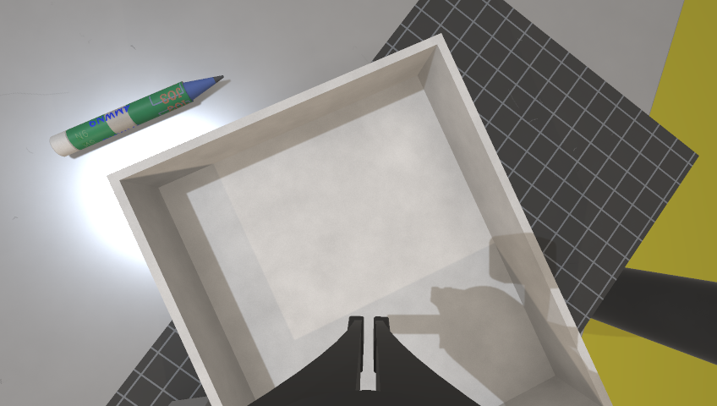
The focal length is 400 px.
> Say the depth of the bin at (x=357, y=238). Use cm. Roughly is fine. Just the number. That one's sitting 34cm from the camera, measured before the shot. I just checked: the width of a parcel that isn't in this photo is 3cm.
34
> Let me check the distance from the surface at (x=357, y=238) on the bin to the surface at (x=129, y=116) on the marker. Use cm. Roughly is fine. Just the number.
21
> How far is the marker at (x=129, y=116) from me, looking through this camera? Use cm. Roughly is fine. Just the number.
32
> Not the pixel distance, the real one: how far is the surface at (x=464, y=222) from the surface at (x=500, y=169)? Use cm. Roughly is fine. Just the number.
7
